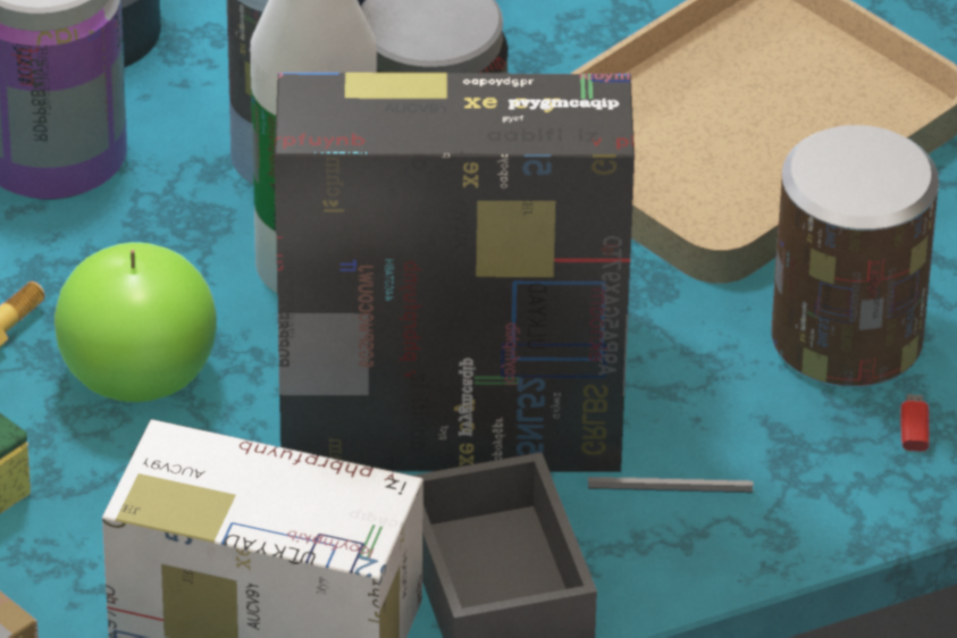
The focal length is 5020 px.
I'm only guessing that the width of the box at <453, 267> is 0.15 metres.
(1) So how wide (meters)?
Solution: 0.16
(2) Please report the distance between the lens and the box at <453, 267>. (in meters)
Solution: 2.29
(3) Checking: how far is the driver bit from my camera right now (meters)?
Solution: 2.36
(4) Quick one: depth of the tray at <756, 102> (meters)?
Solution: 2.57
